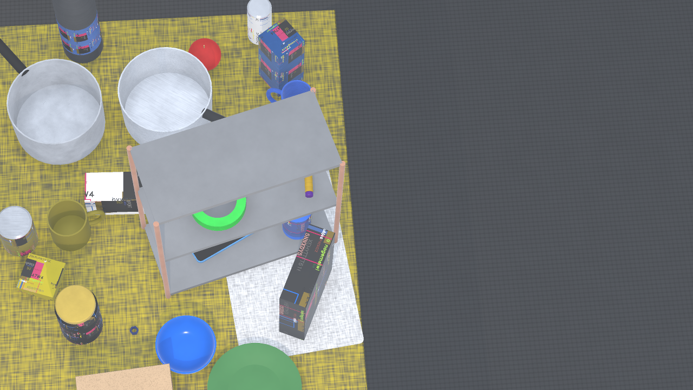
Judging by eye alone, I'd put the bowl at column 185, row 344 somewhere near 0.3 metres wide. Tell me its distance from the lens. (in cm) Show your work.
Real span ≈ 12.3 cm
Edge pixels: (155, 344), (215, 344)
Span in the image = 215 − 155 = 60 px
Focal length ≈ 1740 px
Distance from the camera = focal length × real span / span in the image = 1740 × 12.3 / 60 = 356.7 cm
